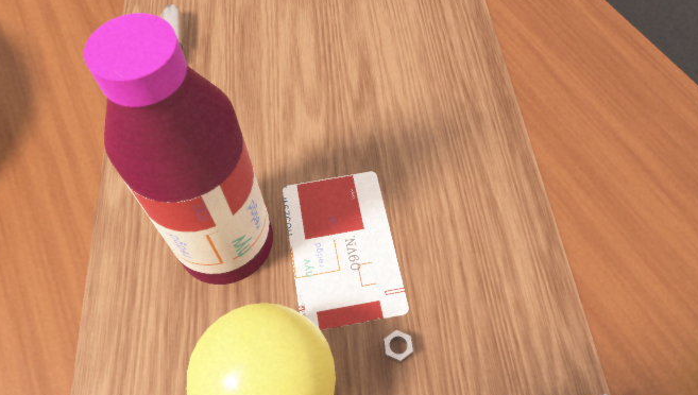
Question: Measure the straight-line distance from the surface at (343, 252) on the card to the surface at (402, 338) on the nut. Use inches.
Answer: 2.2

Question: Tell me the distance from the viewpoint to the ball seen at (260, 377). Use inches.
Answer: 8.7

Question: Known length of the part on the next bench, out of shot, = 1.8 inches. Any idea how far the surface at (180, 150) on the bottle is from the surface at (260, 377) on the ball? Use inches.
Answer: 3.5

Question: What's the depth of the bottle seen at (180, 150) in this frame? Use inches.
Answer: 8.3

